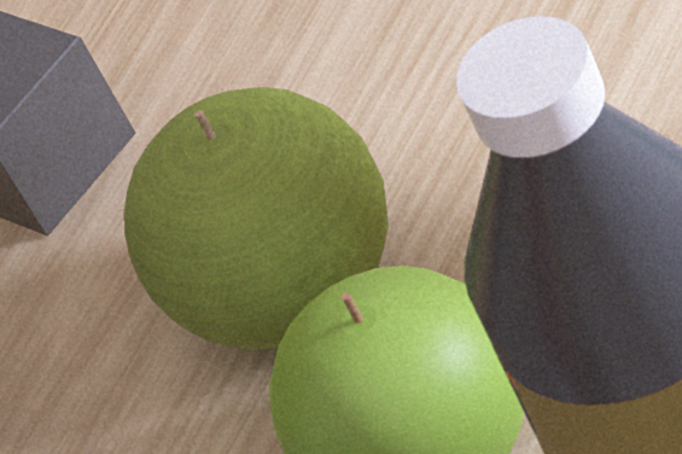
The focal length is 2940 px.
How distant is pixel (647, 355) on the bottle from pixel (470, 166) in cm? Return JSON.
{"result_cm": 25.5}
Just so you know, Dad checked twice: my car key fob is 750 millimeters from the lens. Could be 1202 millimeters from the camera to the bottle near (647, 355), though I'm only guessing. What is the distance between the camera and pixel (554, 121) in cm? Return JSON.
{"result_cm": 63.5}
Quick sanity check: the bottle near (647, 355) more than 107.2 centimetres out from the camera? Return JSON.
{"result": false}
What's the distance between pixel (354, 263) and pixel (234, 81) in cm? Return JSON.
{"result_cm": 14.1}
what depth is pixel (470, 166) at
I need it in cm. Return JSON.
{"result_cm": 91.4}
